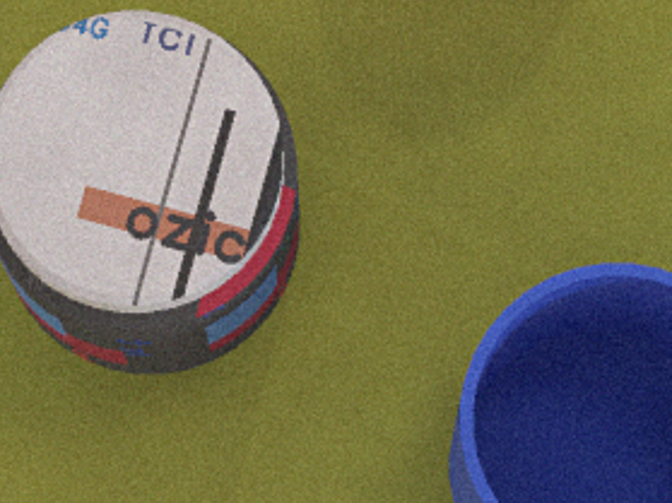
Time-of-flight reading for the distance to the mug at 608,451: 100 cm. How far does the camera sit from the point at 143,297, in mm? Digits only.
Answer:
913
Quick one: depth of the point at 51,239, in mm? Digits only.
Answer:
915
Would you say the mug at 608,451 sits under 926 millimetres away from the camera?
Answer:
No.
